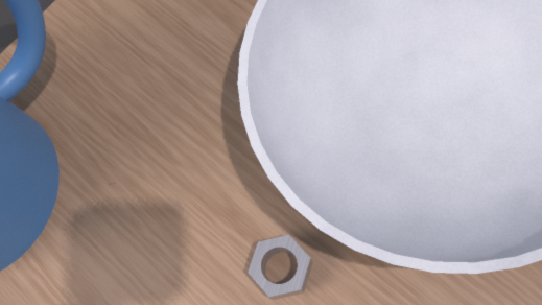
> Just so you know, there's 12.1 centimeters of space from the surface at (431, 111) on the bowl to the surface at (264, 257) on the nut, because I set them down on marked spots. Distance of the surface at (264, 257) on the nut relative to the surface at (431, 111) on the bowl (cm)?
12.1 centimeters
